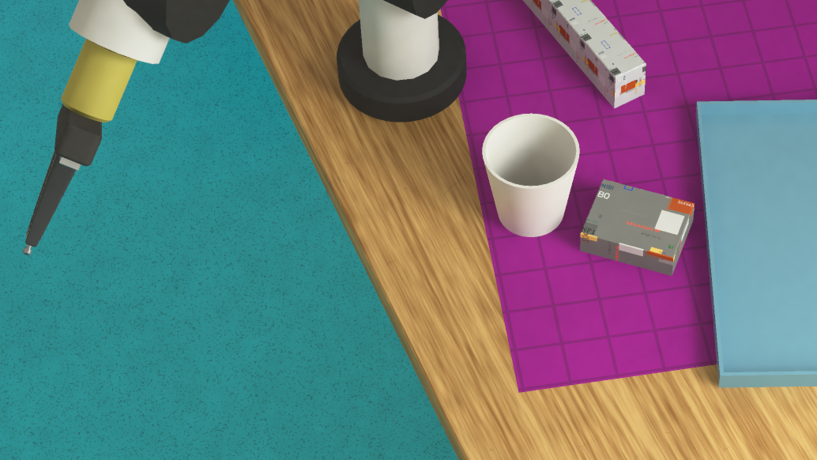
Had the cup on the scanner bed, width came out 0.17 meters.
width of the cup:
0.17 meters
